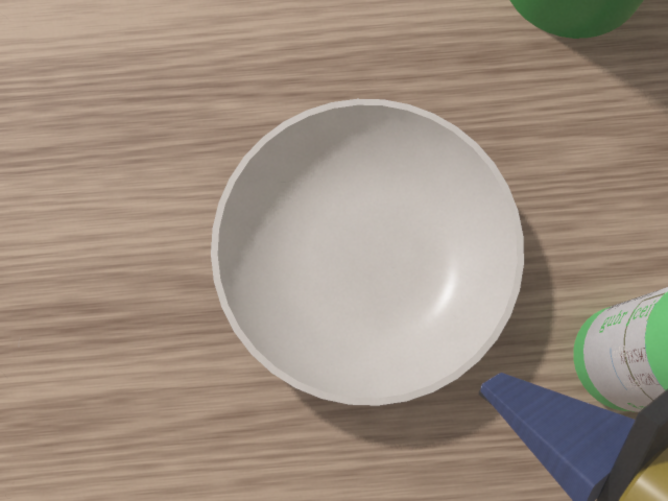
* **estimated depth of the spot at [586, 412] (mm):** 218
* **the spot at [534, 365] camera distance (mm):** 343
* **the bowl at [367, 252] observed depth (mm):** 350
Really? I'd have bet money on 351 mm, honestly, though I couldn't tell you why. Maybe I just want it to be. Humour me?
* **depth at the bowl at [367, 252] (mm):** 350
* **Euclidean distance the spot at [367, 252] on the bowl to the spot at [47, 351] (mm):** 158
